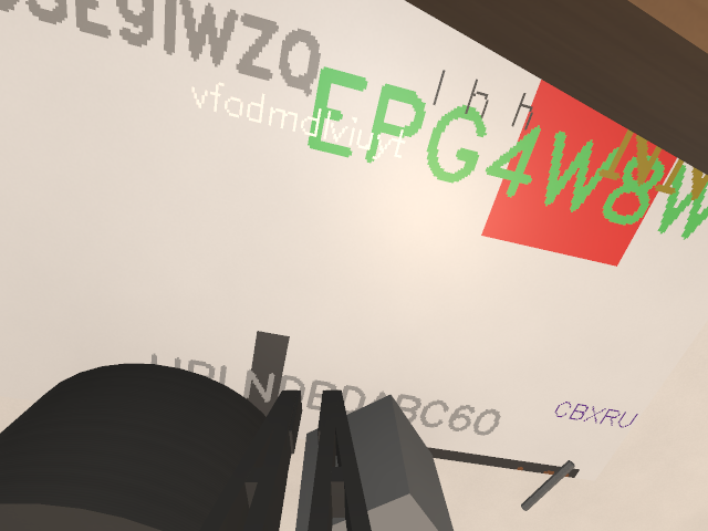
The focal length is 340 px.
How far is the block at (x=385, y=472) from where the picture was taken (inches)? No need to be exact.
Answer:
The range from the camera to the block at (x=385, y=472) is 4 in.
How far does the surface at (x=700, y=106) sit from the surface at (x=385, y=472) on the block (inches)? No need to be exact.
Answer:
The direct distance between the surface at (x=385, y=472) on the block and the surface at (x=700, y=106) works out to 5 in.
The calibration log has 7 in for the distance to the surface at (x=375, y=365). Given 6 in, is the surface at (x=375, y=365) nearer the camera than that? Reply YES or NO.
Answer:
NO
